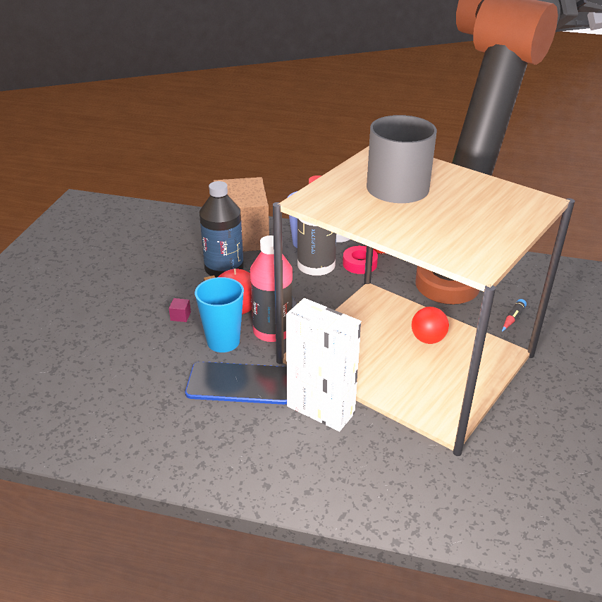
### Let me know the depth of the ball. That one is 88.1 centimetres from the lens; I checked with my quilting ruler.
88.1 centimetres

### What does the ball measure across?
4.3 centimetres

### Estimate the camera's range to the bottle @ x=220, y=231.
98.3 centimetres

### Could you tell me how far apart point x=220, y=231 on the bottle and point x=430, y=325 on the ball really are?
31 centimetres

